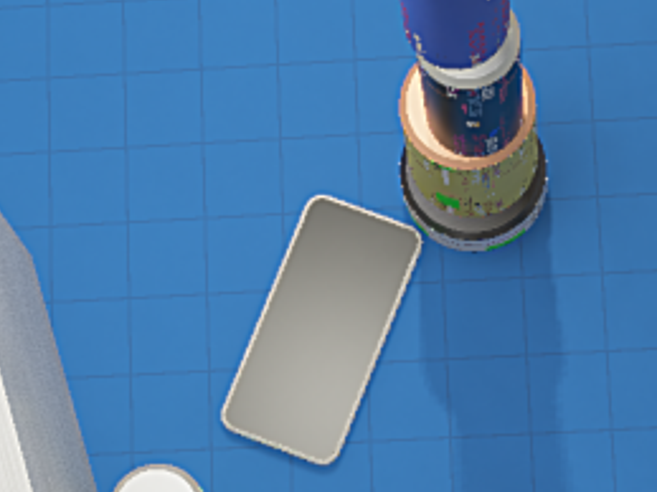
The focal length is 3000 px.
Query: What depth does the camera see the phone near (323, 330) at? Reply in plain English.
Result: Looks like 1.74 meters.
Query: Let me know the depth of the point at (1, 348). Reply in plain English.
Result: 1.49 meters.
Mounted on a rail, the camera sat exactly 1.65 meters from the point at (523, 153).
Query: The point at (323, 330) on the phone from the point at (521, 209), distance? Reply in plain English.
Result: Straight line: 0.14 meters.
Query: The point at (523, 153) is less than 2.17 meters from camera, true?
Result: Yes.
